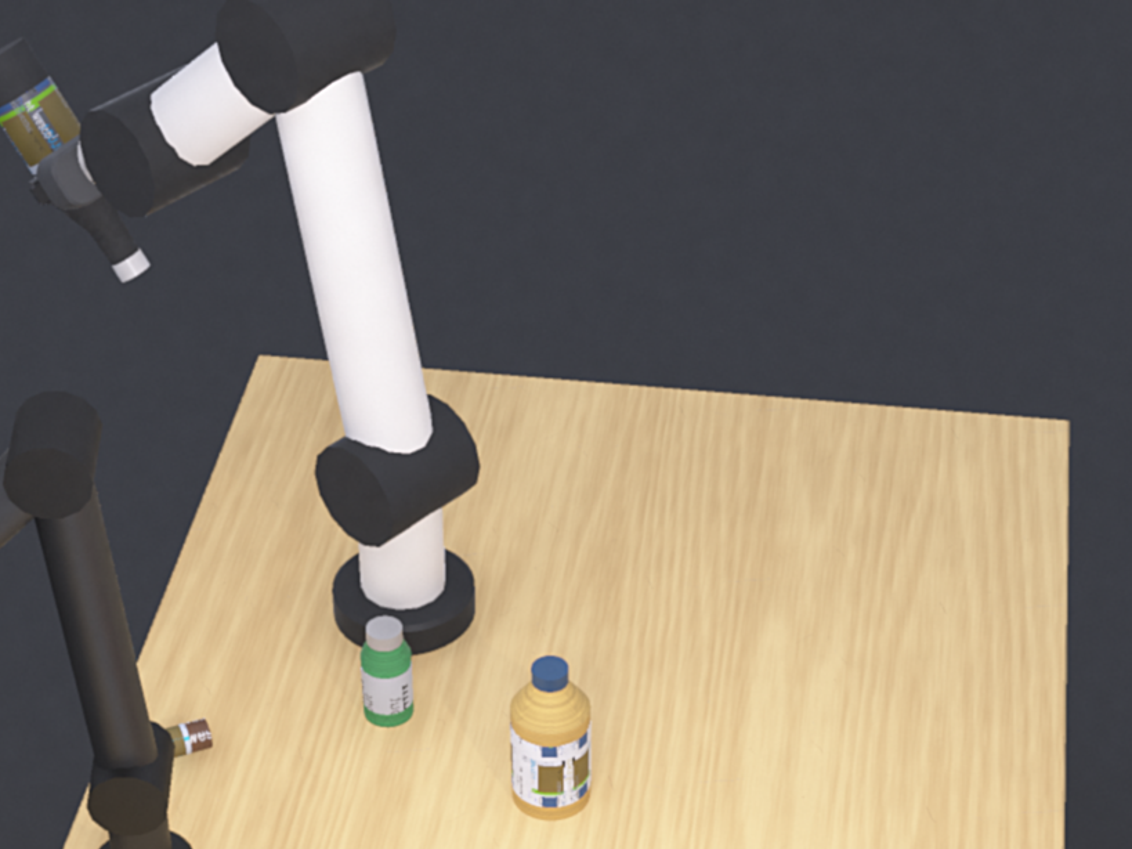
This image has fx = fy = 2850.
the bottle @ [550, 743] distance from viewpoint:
226 cm
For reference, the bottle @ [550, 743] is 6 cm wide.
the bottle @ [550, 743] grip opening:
6 cm
